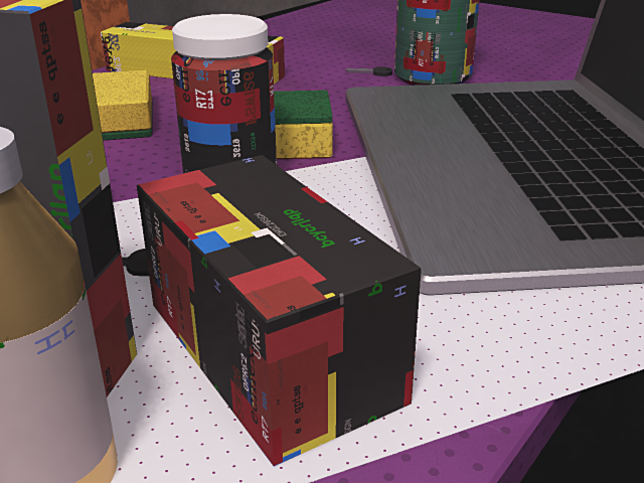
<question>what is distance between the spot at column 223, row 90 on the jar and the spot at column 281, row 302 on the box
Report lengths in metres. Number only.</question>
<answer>0.23</answer>
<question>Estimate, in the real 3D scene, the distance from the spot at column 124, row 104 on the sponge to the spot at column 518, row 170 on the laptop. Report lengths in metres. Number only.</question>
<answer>0.31</answer>
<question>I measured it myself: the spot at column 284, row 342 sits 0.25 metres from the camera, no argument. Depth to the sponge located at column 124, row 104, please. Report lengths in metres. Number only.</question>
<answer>0.54</answer>
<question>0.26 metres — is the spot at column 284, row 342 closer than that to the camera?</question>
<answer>Yes.</answer>
